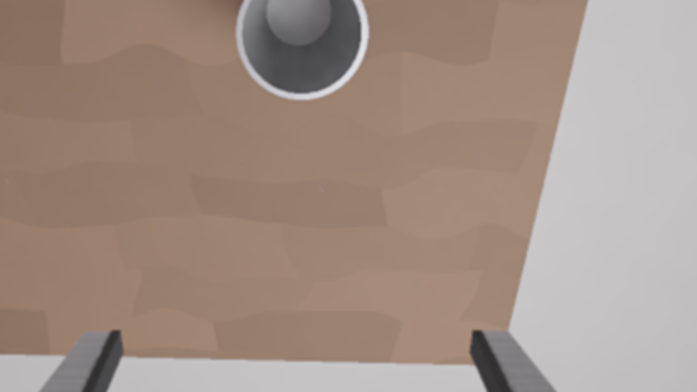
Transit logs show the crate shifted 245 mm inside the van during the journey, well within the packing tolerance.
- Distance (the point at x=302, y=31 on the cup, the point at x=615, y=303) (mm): 1426
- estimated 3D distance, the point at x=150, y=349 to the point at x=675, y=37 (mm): 1252
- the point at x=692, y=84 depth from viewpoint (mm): 1346
